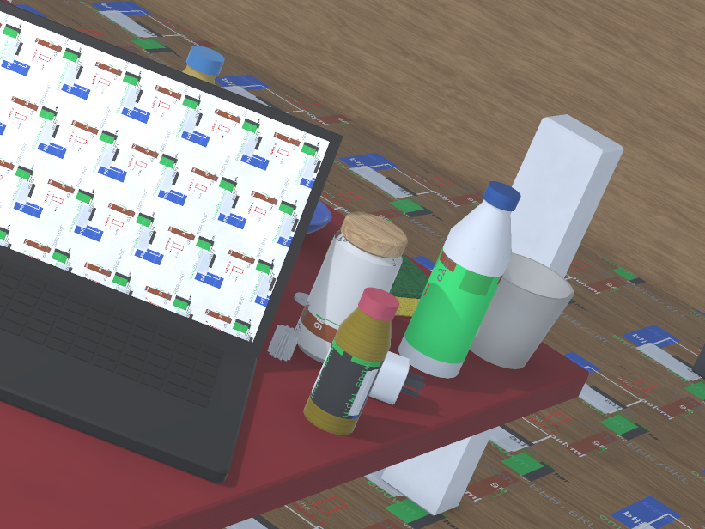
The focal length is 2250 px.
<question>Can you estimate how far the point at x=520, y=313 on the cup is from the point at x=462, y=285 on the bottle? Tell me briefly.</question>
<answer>roughly 0.1 m</answer>
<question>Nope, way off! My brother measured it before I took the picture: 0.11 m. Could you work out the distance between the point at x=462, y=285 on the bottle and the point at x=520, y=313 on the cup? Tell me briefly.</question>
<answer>Based on your figure, 0.11 m.</answer>
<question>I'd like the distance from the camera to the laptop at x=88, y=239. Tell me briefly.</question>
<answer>2.01 m from the camera.</answer>
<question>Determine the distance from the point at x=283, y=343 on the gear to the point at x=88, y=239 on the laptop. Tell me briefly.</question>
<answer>I get 0.2 m.</answer>
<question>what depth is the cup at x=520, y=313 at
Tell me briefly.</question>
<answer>The depth is 2.21 m.</answer>
